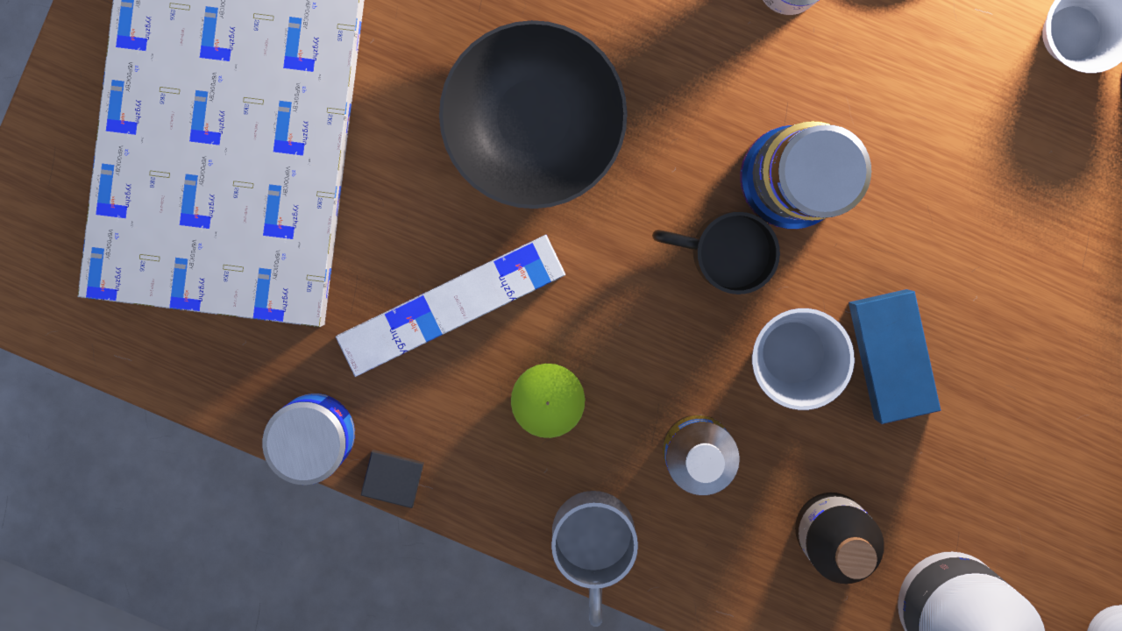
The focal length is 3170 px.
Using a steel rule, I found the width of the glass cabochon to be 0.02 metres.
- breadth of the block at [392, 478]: 0.04 metres
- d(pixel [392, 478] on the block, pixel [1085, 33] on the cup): 0.68 metres
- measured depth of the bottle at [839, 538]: 2.44 metres
